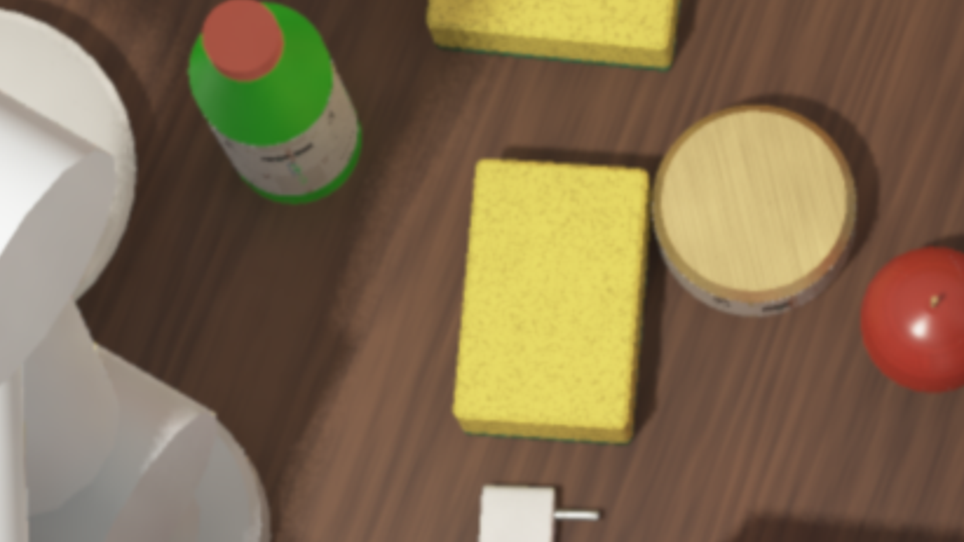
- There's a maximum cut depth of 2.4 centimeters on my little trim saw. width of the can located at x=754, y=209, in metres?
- Probably around 0.08 metres.
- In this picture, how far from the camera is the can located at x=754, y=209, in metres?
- Looks like 1.76 metres.
